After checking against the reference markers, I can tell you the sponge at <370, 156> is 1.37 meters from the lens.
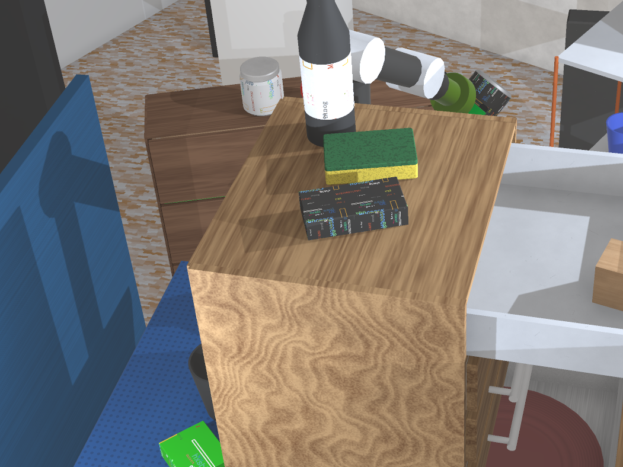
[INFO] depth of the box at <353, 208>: 1.3 meters
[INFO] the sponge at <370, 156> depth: 1.37 meters
